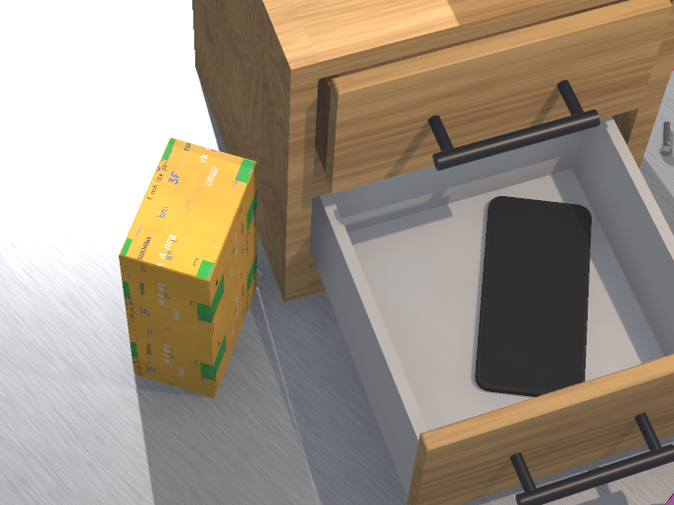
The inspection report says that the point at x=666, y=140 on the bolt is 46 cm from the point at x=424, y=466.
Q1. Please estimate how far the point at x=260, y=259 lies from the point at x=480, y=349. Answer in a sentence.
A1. Measured point to point, the point at x=260, y=259 and the point at x=480, y=349 are 21.2 cm apart.

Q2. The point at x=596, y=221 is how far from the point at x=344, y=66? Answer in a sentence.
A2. Between the point at x=344, y=66 and the point at x=596, y=221, the distance is 38.7 cm.

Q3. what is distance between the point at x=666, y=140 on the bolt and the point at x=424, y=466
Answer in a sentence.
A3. Between the point at x=666, y=140 on the bolt and the point at x=424, y=466, the distance is 46 cm.

